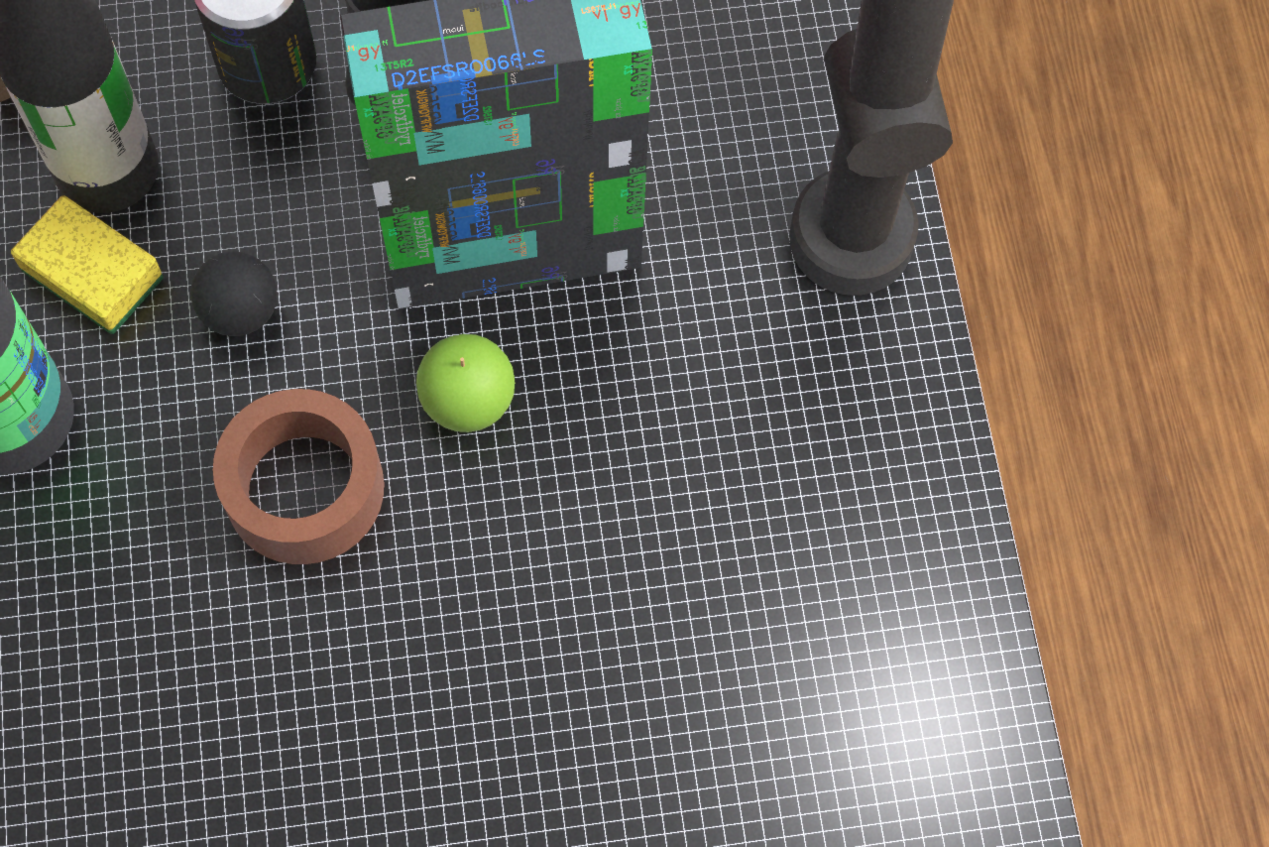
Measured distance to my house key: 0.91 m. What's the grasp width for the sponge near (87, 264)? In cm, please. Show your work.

Depth: about 143.4 cm
Edges: (62, 299), (112, 228)
Apparent span = sqrt((112 - 62)^2 + (299 - 228)^2) = 87 px
Focal length: about 2050 px
Actual span = depth * apparent span / focal length = 143.4 * 87 / 2050 = 6.1 cm
